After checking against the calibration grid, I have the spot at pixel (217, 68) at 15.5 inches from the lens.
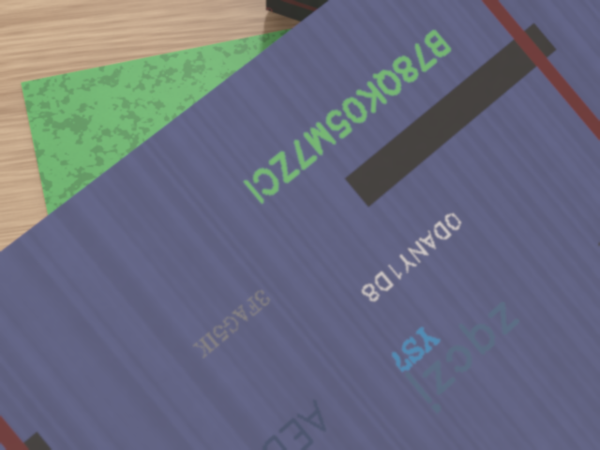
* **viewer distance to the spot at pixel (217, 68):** 15.5 inches
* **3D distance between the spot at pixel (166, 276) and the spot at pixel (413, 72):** 1.8 inches
